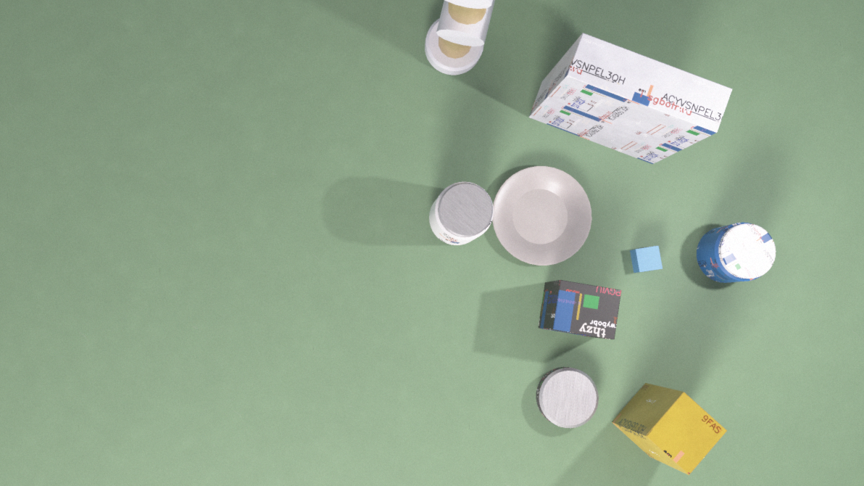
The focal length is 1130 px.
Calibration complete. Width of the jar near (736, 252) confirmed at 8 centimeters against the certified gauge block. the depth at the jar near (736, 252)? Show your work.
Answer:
True size: about 8.0 cm (your figure)
Opposite edges: (733, 224), (738, 281)
Size in the image = sqrt((738 - 733)^2 + (281 - 224)^2) = 57 px
Depth = focal length * true size / size in the image = 1130 * 8.0 / 57 = 158.6 cm
